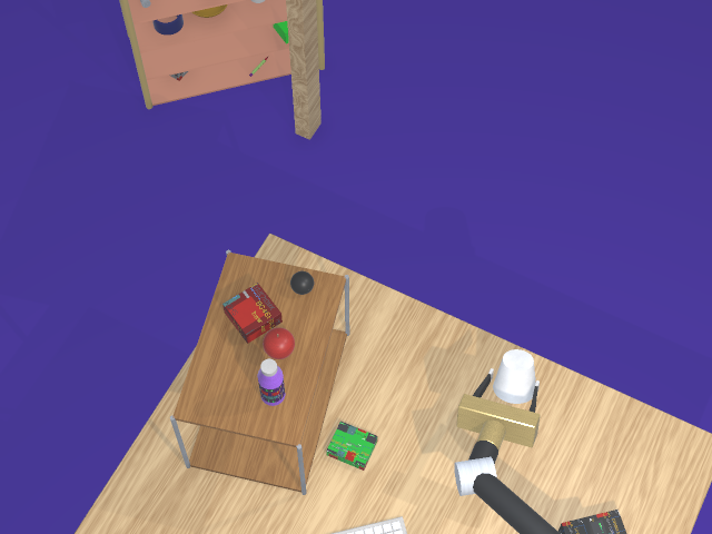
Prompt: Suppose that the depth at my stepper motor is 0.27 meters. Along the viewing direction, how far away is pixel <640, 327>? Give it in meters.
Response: 3.68

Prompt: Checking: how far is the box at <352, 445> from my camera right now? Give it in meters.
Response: 2.59

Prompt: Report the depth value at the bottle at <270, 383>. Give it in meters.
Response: 2.3

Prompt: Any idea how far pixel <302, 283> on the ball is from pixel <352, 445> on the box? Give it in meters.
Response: 0.37

